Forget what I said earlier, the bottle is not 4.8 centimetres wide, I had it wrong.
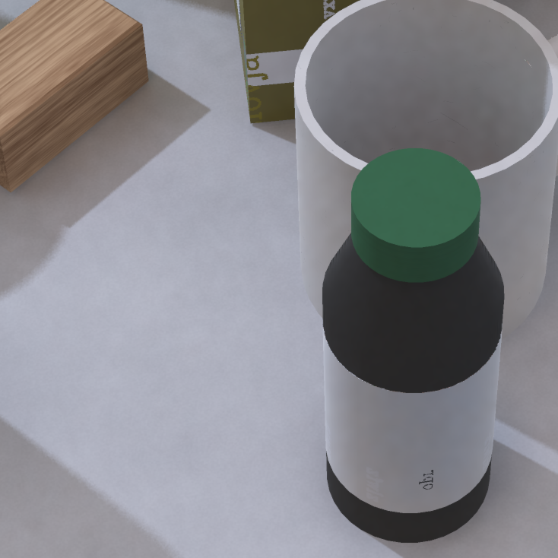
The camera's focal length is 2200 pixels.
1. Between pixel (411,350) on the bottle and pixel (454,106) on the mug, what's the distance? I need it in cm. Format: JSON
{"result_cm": 13.6}
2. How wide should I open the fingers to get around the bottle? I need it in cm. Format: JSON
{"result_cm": 4.3}
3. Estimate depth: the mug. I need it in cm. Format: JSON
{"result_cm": 63.9}
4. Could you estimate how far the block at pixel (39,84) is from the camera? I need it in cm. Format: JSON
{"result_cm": 65.1}
